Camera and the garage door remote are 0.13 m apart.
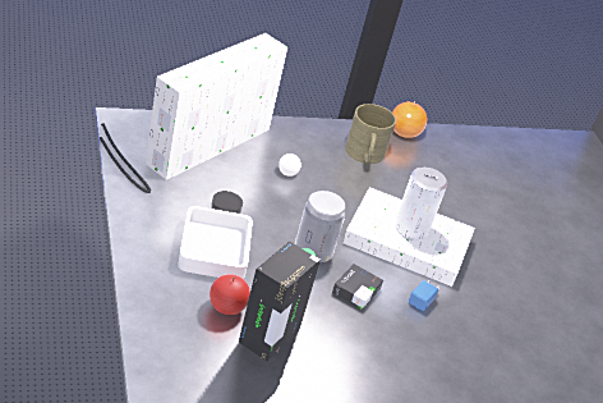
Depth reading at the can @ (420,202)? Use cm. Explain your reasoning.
True size ≈ 13.4 cm
Edge pixels: (408, 237), (433, 169)
Size in the image = √((433 - 408)² + (237 - 169)²) = 72 px
Focal length ≈ 1050 px
Distance = focal length × true size / size in the image = 1050 × 13.4 / 72 = 195.4 cm
